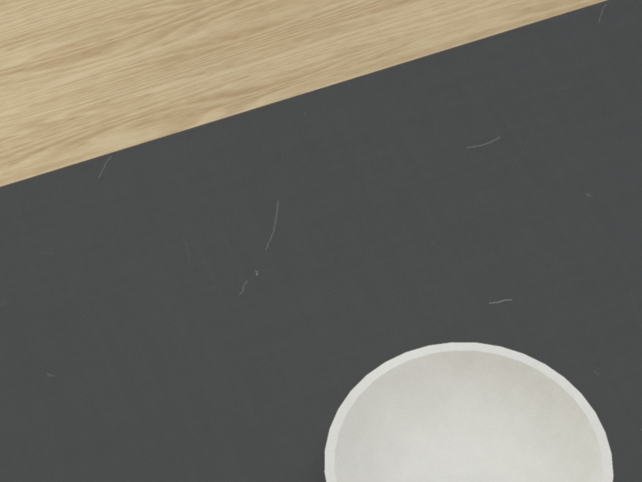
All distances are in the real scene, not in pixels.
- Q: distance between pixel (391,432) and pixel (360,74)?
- It comes to 105.6 centimetres.
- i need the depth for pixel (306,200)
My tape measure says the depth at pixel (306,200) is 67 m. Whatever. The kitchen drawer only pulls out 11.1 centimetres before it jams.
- That 67 m doesn't fit this picture. I'd estimate 67 centimetres.
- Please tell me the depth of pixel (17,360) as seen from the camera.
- It's roughly 63.1 centimetres from the lens.
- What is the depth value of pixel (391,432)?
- I'd say 60.6 centimetres.
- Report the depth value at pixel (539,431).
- The camera is 60.6 centimetres from pixel (539,431).
